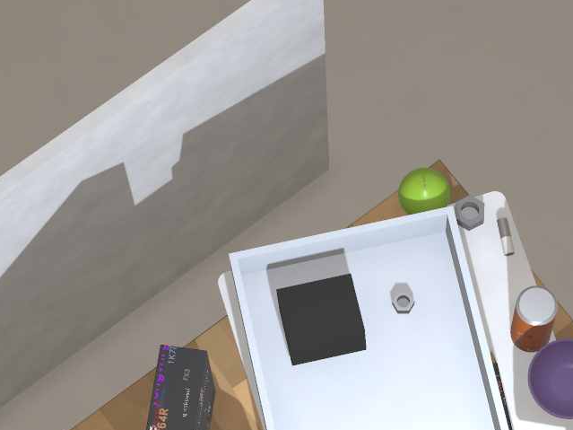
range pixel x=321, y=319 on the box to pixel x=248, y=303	0.13m
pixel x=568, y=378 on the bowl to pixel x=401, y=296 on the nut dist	0.24m
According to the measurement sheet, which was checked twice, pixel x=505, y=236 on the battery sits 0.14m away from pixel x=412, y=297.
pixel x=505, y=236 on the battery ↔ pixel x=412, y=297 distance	0.14m
